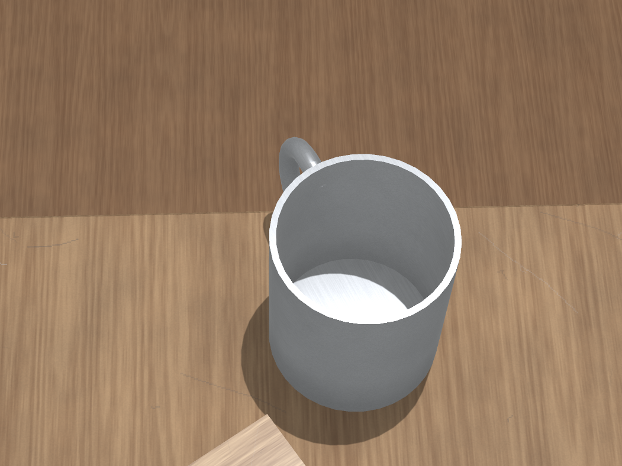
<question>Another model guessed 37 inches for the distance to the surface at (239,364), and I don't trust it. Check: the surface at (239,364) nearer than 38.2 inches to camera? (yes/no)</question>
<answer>Yes.</answer>
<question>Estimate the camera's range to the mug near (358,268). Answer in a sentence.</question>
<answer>The camera sees the mug near (358,268) at a depth of 29.8 inches.</answer>
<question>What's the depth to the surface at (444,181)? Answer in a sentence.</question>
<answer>The surface at (444,181) is at a depth of 67.2 inches.</answer>
